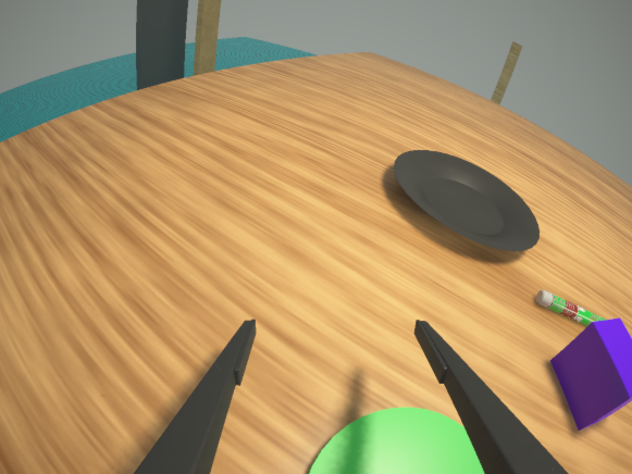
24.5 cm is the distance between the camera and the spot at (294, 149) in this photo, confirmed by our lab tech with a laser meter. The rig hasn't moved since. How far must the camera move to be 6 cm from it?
18.5 cm.
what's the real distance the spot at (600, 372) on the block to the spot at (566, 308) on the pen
Approx. 6.2 cm.
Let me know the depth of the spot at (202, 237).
Approx. 16 cm.
